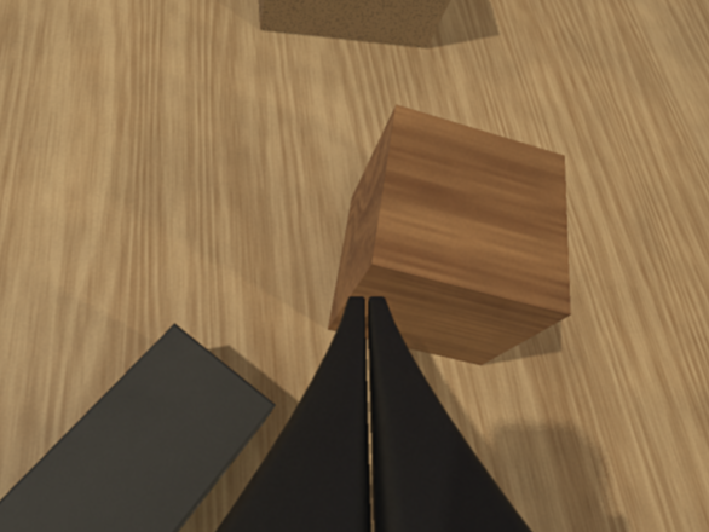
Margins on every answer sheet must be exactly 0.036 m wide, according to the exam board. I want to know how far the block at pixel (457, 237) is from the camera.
Roughly 0.164 m.
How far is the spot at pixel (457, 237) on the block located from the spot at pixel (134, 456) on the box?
Roughly 0.106 m.
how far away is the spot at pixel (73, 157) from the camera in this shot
Roughly 0.207 m.
